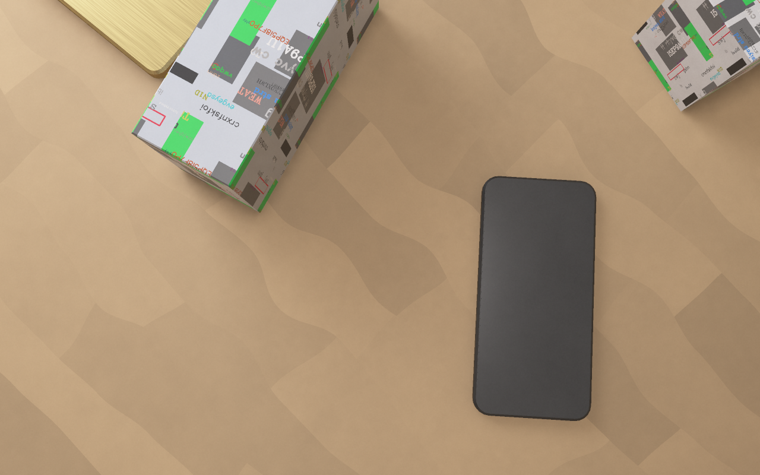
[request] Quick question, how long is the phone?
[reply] 16 centimetres.
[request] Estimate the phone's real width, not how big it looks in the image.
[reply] 7.8 centimetres.
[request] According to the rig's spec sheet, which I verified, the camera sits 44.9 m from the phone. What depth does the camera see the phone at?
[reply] Roughly 44.9 centimetres. The 44.9 m figure must have the wrong number or unit.
